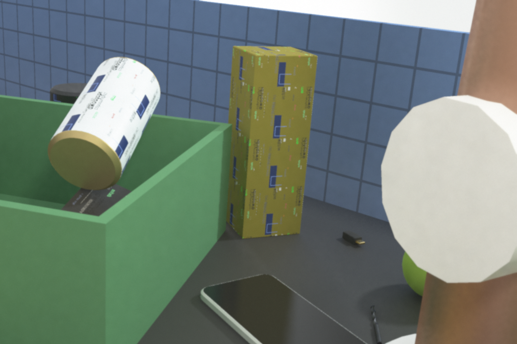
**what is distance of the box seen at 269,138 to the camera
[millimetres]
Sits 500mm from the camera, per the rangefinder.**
500mm, going by the figure you gave.

